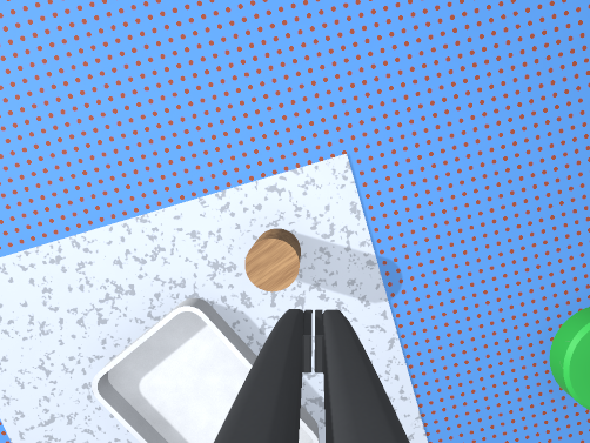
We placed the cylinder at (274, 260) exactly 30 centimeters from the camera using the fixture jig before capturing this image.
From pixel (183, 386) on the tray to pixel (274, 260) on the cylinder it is 16.6 centimeters.
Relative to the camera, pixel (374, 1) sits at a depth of 32.3 centimeters.
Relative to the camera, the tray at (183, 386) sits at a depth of 36.9 centimeters.
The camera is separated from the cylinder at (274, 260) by 30 centimeters.
